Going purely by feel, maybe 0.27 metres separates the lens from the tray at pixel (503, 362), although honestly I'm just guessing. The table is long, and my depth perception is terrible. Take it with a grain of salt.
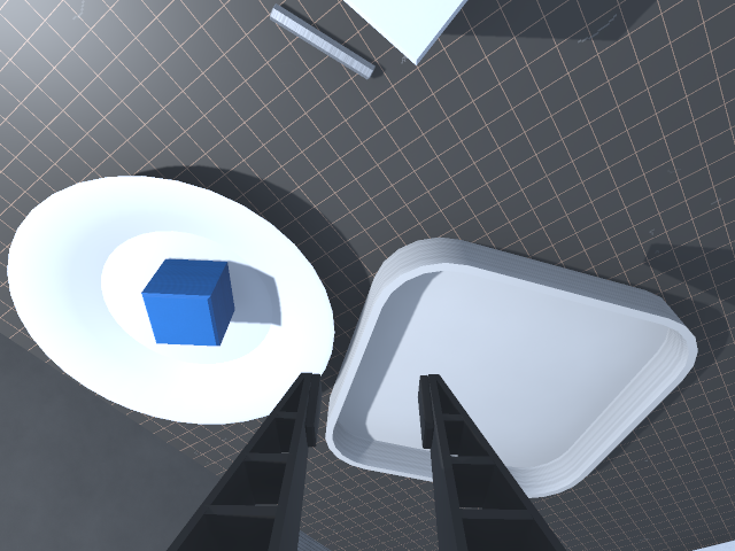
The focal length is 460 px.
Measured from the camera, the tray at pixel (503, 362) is 0.28 metres away.
